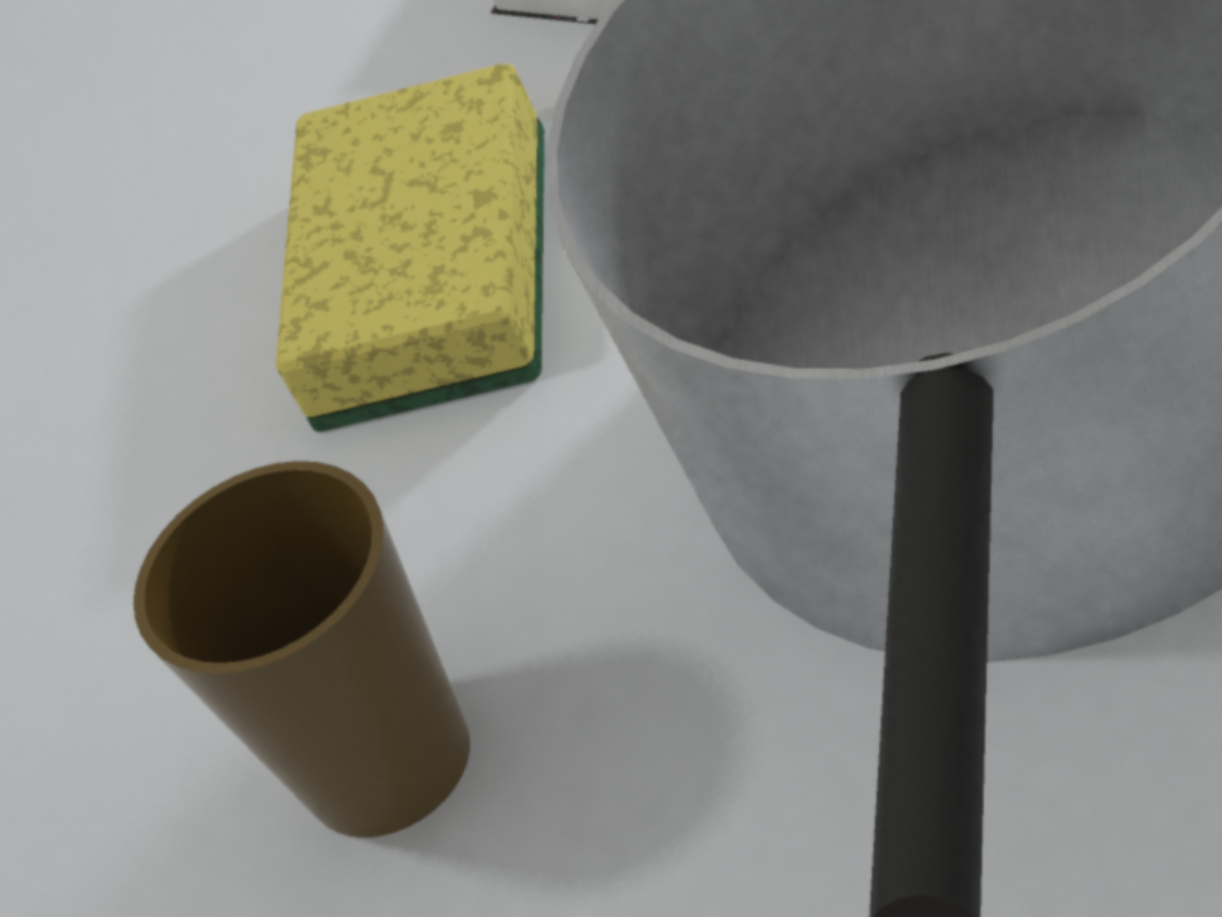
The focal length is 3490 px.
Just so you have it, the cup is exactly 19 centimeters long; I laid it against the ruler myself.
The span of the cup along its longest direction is 19 centimeters.
